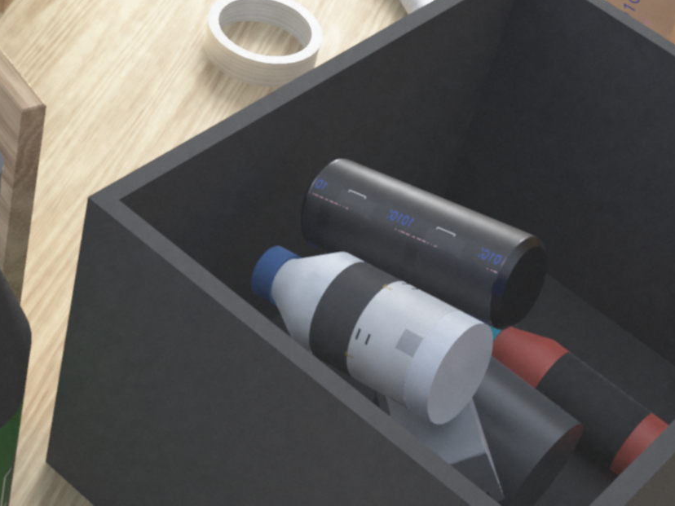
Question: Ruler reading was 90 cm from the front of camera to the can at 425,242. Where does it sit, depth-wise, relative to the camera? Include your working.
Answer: Distance from the camera = 90.0 cm (as stated)
There's nothing to calculate: the depth is 90.0 cm.
